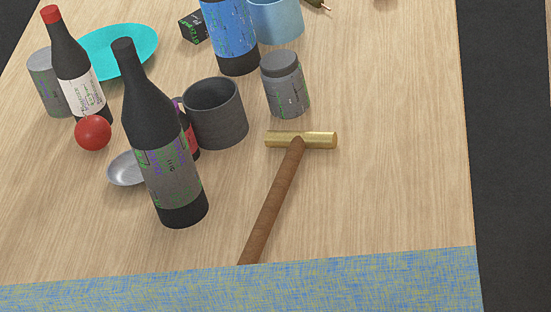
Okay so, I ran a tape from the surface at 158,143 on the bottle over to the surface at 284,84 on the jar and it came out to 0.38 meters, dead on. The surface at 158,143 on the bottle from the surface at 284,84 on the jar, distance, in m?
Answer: 0.38 meters
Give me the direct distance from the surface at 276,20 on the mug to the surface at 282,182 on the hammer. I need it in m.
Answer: 0.56 meters
